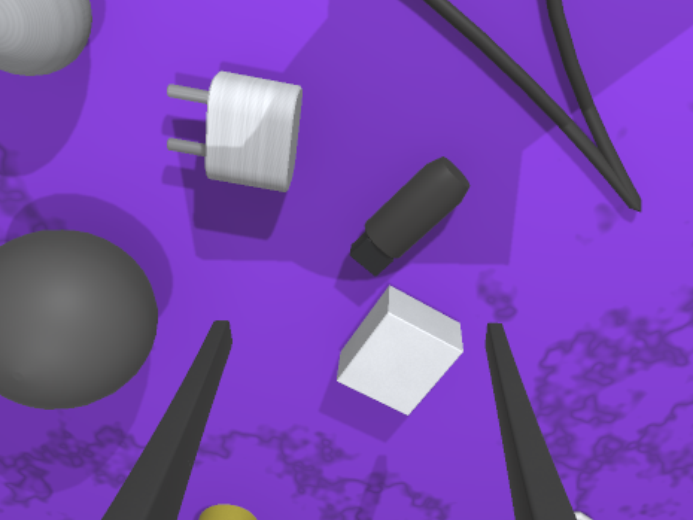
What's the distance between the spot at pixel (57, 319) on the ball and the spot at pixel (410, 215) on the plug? 12.4 cm.
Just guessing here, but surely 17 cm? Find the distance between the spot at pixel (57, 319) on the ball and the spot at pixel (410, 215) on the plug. 12.4 cm.
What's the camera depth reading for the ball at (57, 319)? 21.9 cm.
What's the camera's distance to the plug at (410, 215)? 23.6 cm.
